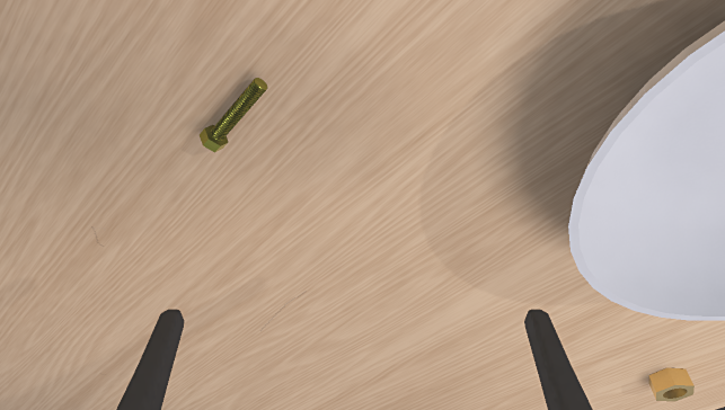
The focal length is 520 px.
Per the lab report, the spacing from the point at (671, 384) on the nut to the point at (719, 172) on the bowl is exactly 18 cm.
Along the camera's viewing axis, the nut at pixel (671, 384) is 33.6 cm out.
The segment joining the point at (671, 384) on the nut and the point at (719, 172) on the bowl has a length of 18 cm.
